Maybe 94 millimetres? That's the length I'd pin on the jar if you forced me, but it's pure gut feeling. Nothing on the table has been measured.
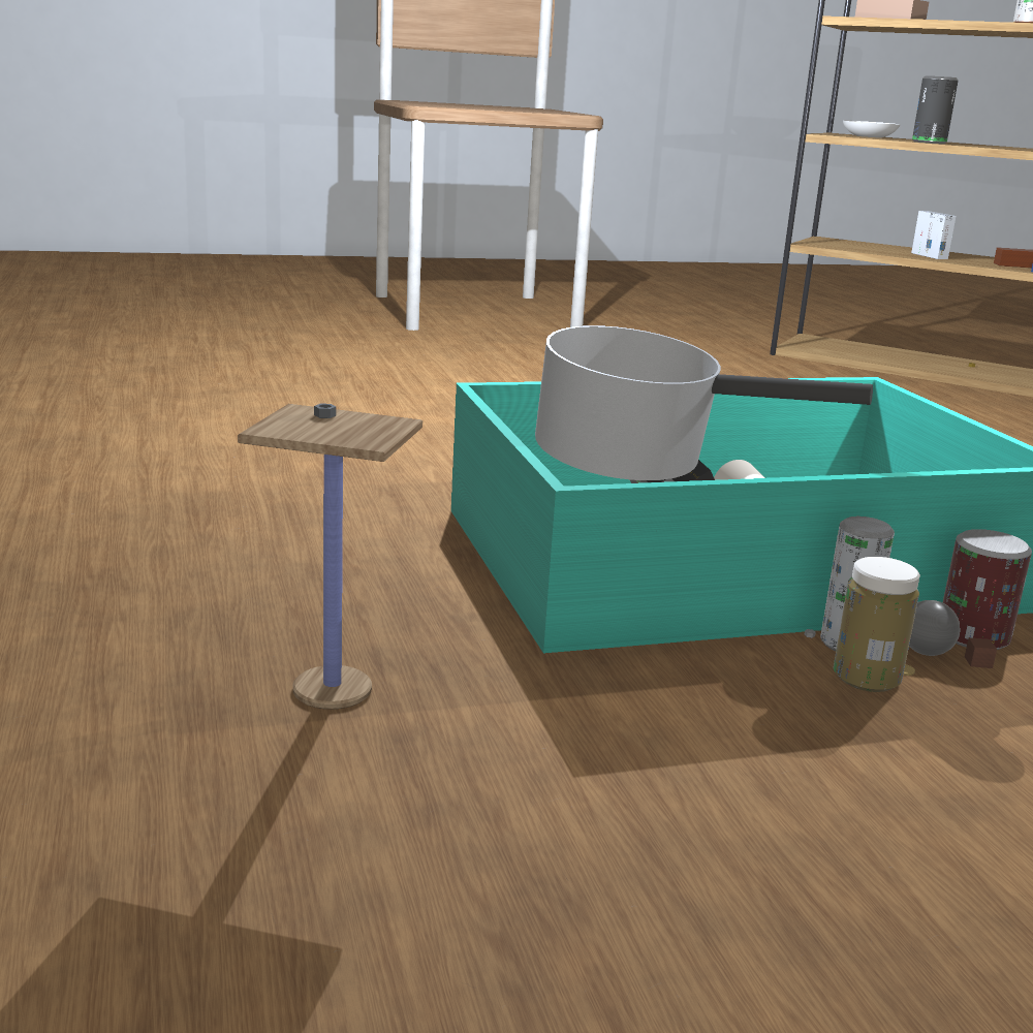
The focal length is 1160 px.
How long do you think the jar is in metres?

About 0.128 m, I think.

